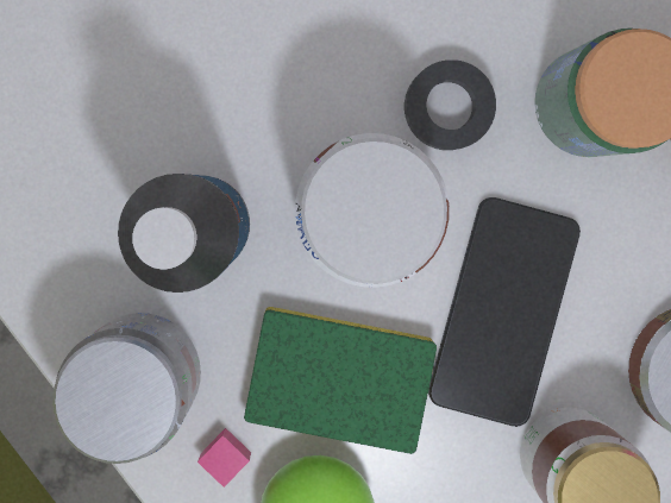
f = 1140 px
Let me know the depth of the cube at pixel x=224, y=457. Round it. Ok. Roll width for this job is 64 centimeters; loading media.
Roughly 73 centimeters.

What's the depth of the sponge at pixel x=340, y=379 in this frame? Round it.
It's about 73 centimeters away.

